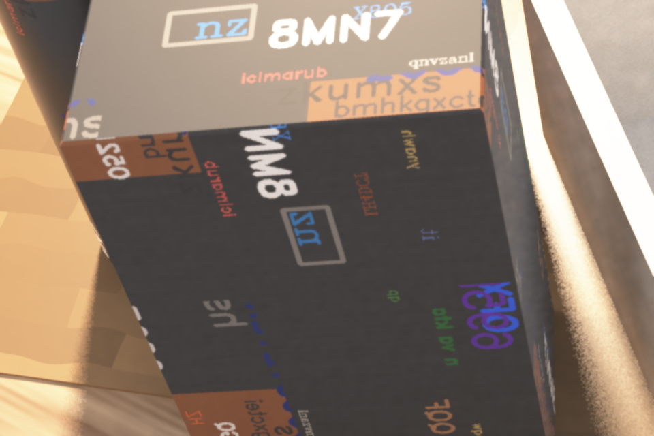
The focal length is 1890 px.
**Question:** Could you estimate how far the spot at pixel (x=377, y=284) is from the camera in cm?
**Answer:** 45.8 cm

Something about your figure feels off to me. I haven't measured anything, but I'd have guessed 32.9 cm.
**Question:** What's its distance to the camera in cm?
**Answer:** 45.8 cm

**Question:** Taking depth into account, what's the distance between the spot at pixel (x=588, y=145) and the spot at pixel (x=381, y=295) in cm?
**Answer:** 8.9 cm

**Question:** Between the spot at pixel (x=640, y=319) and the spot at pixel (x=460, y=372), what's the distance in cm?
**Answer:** 6.2 cm

